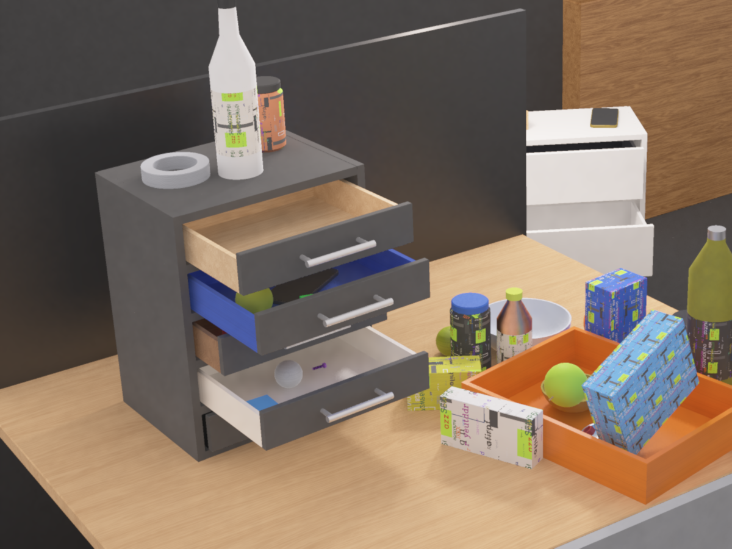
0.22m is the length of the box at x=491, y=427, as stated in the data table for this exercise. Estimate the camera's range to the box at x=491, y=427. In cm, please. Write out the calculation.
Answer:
Real size = 22.0 cm (given)
Opposite edges: (441, 414), (542, 440)
Size in the image = √((542 − 441)² + (440 − 414)²) = 104 px
Focal length ≈ 1520 px
Distance from the camera = focal length × real size / size in the image = 1520 × 22.0 / 104 = 321.5 cm
